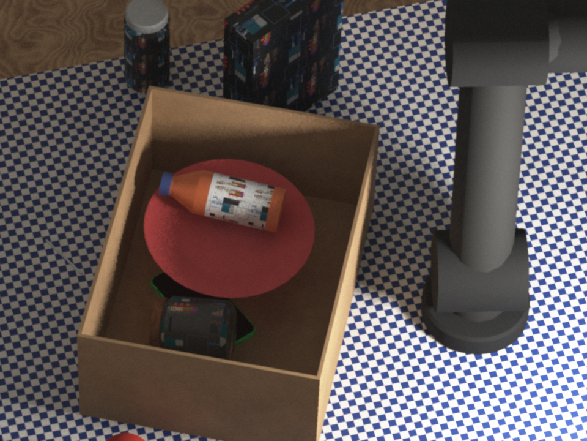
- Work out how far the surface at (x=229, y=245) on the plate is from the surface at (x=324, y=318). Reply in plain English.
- They're about 0.15 m apart.
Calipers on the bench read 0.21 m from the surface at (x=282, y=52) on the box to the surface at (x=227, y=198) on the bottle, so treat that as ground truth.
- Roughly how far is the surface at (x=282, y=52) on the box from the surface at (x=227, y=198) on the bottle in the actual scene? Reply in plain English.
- I get 0.21 m.
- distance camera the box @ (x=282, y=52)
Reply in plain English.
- Depth: 4.24 m.
